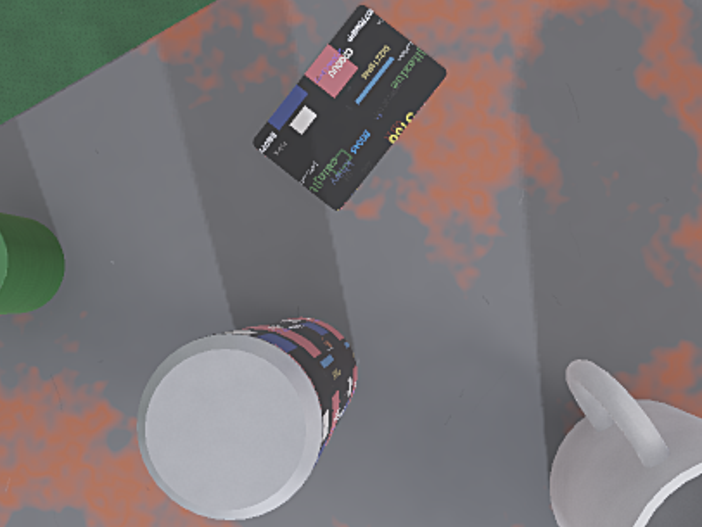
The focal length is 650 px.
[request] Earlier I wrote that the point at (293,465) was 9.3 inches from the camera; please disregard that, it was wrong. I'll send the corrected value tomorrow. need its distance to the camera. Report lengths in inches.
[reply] 7.1 inches.
